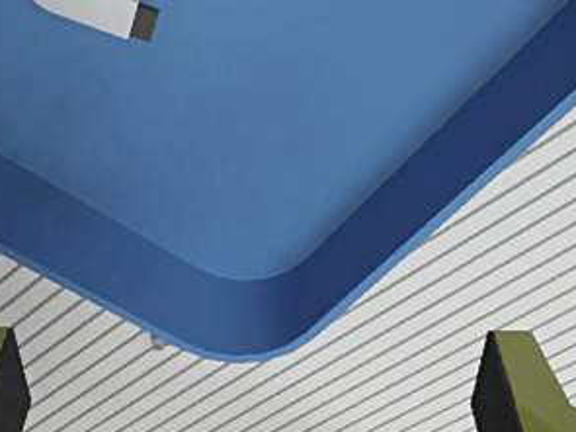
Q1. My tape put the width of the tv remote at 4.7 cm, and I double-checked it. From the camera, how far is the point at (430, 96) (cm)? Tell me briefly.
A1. 34.2 cm.

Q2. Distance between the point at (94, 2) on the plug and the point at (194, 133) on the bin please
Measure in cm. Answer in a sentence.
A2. They're about 7.1 cm apart.

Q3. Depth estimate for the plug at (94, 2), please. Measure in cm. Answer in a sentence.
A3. I'd say 31.1 cm.

